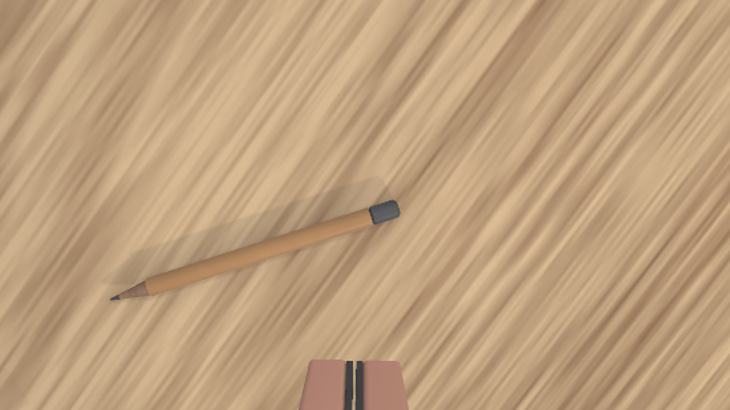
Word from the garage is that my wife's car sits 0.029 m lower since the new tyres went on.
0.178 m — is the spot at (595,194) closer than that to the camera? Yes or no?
no
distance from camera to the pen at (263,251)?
I'd estimate 0.201 m.
